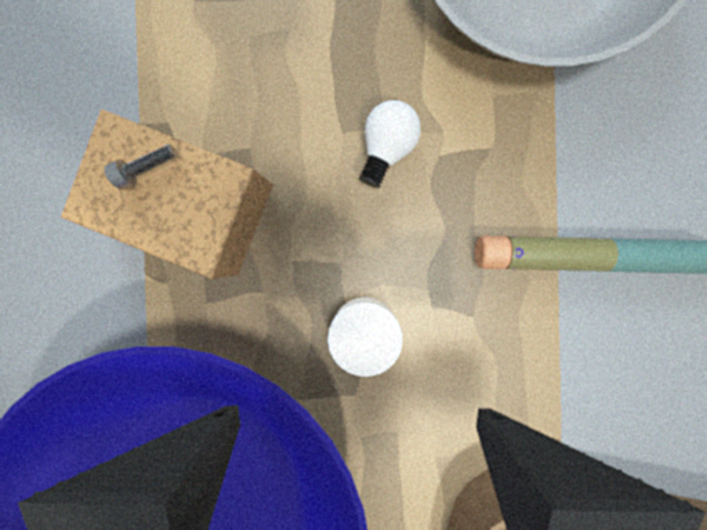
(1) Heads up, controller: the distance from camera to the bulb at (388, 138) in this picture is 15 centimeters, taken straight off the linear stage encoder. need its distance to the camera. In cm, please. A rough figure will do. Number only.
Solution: 15
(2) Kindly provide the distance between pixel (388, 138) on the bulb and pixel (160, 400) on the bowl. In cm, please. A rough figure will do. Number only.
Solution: 16
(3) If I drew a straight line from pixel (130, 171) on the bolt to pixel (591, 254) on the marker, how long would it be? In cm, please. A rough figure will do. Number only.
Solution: 19
